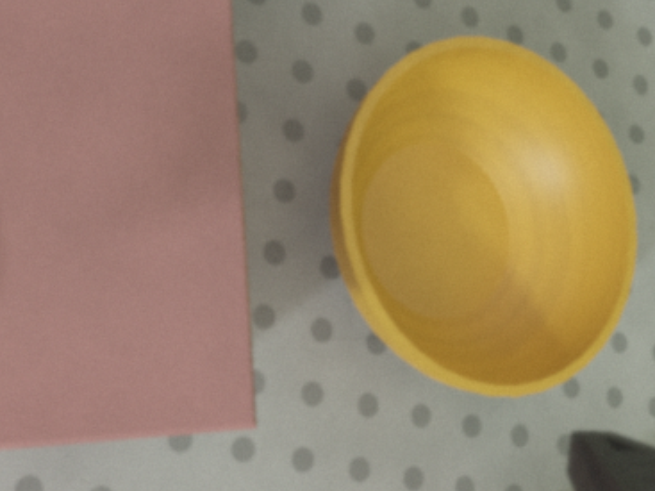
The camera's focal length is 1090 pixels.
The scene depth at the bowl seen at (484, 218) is 335 mm.
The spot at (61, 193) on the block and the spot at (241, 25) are 120 mm apart.
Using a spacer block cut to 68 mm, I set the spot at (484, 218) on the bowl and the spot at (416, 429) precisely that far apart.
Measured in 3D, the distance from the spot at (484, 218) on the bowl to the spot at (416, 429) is 68 mm.
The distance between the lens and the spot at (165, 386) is 210 mm.
